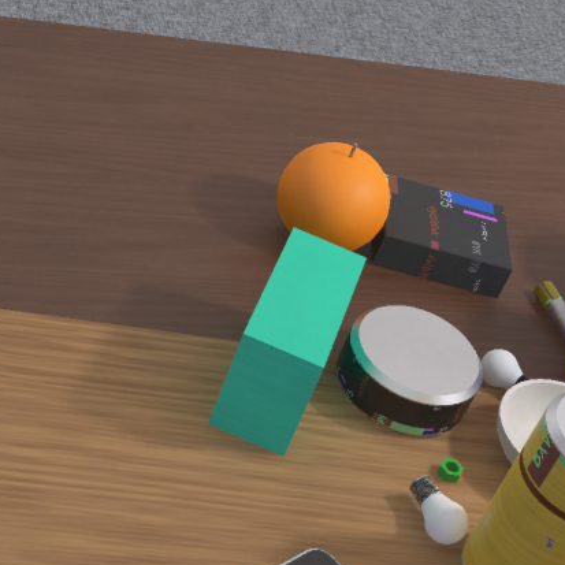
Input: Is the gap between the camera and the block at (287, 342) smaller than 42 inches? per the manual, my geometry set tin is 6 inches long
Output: yes
